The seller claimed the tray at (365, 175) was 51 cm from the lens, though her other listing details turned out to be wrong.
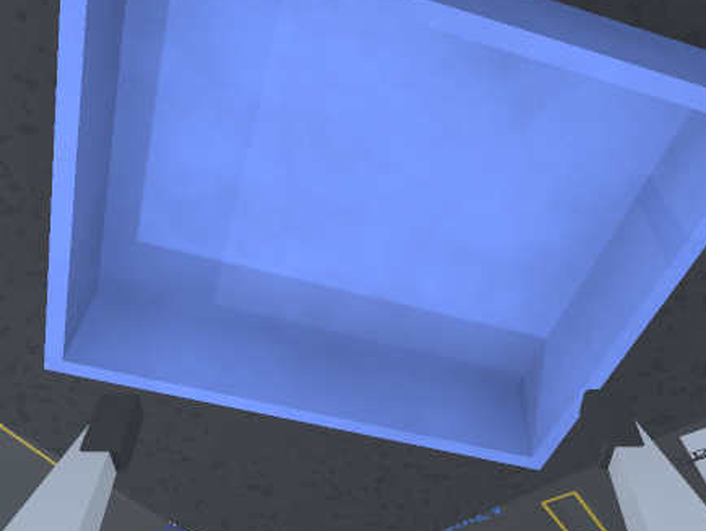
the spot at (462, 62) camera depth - 22 cm
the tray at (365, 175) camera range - 24 cm
